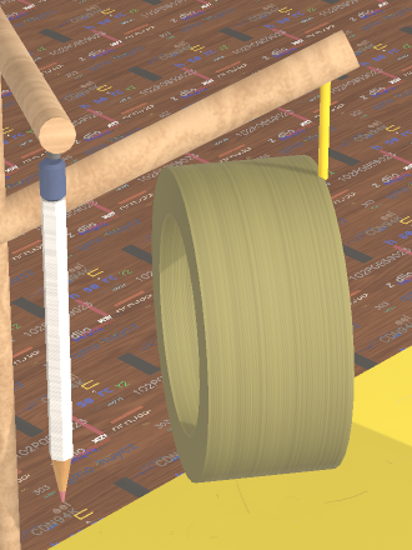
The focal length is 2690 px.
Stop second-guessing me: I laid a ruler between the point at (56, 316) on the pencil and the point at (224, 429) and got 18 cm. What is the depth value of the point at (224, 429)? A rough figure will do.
99 cm
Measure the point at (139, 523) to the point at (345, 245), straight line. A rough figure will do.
219 cm
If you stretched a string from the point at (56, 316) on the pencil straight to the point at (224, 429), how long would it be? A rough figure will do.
18 cm
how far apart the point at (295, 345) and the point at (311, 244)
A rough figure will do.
4 cm
